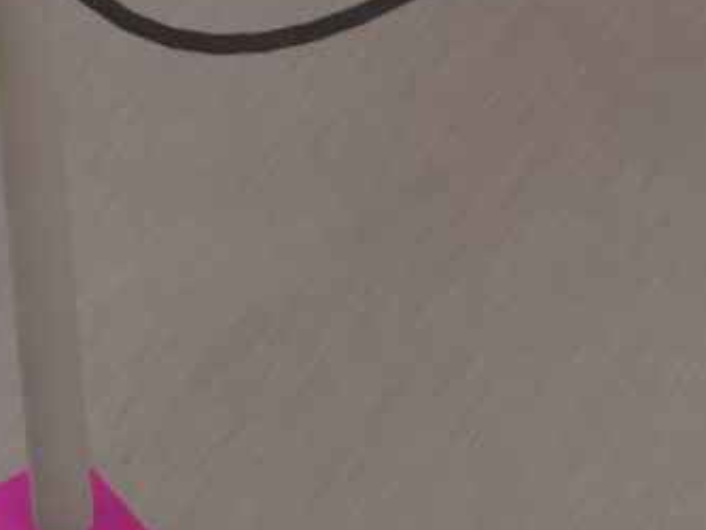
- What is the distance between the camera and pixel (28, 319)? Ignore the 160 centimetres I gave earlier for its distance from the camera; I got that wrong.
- 181 centimetres
